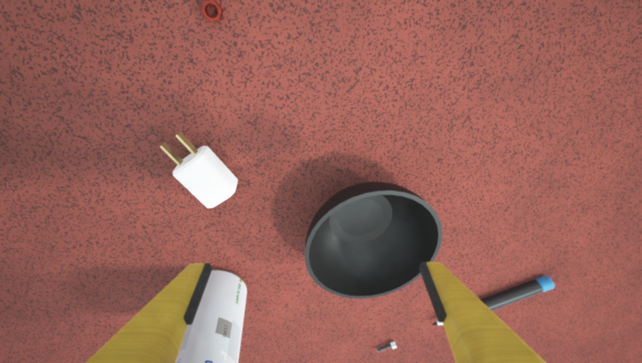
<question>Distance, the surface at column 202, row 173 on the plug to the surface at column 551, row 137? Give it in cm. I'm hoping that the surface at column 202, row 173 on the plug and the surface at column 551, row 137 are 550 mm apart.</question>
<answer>Roughly 26.5 centimeters</answer>
